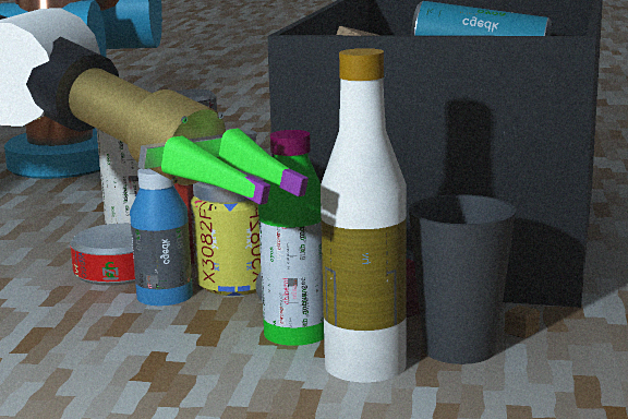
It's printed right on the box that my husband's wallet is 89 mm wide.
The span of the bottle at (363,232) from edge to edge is 57 mm.
